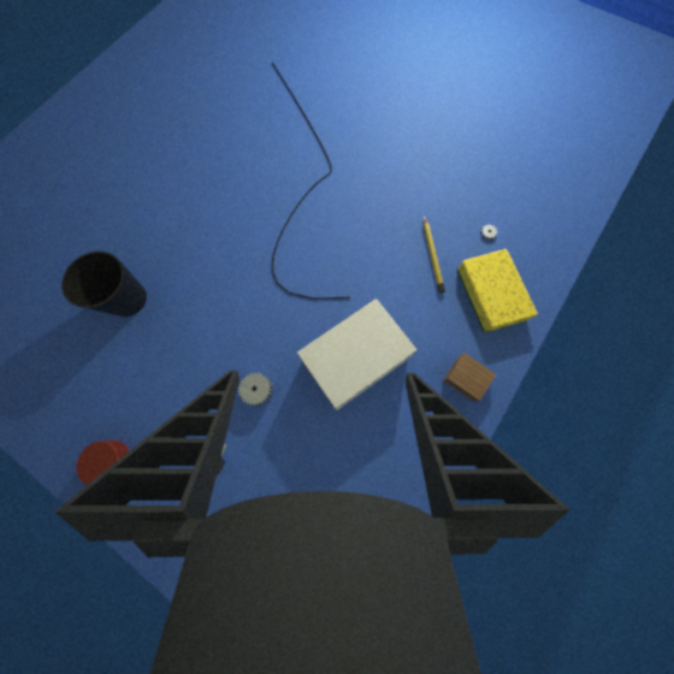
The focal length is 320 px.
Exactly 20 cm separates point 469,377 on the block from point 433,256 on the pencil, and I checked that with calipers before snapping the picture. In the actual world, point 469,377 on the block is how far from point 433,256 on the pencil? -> 20 cm
